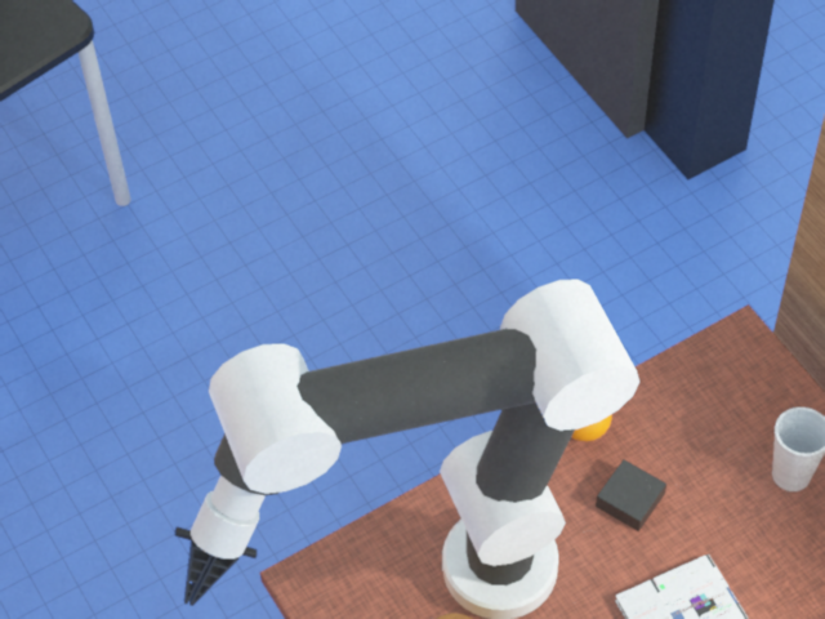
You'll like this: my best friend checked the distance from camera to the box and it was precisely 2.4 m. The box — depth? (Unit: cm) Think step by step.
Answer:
Depth = 240.0 cm (given)
No estimate is needed, so the answer is 240.0 cm.
